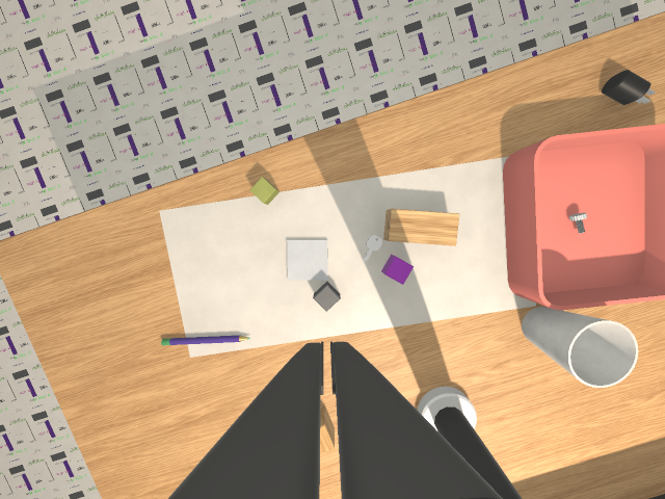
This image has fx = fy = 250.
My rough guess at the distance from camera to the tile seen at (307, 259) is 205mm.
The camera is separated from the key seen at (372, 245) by 396mm.
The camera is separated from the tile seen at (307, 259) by 396mm.
